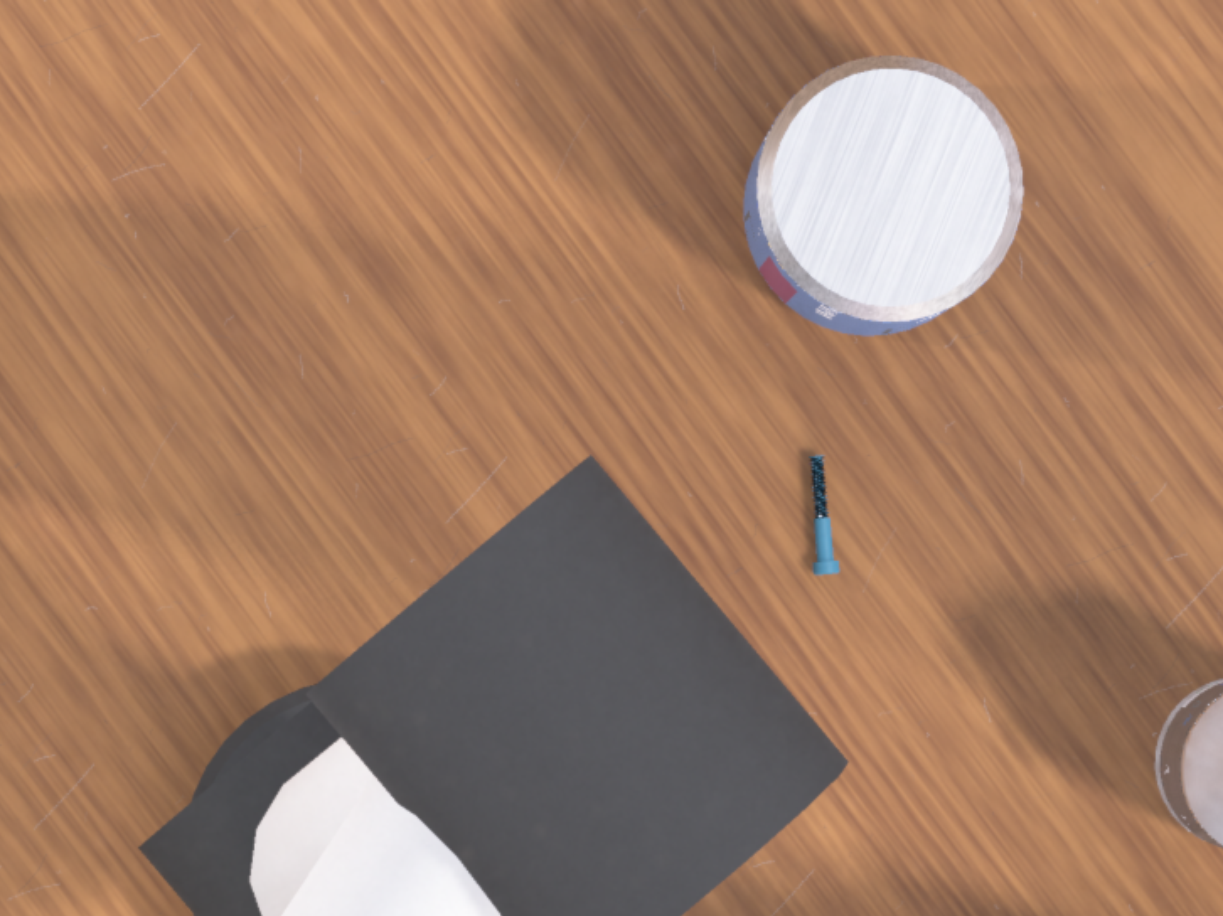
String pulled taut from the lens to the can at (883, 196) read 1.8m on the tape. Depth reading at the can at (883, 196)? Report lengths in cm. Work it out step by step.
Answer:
Distance ~ 180.0 cm, as given
No estimate is needed, so the answer is 180.0 cm.
